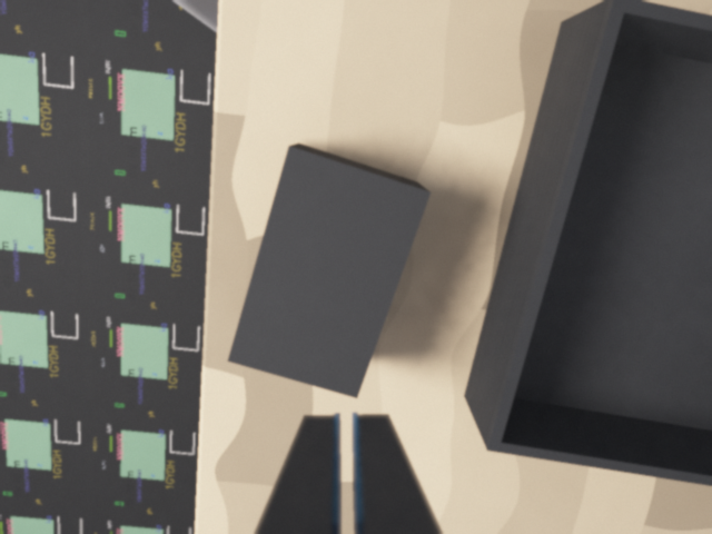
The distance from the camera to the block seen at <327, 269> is 22 cm.
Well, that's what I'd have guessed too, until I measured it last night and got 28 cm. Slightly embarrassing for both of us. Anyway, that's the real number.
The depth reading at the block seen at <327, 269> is 28 cm.
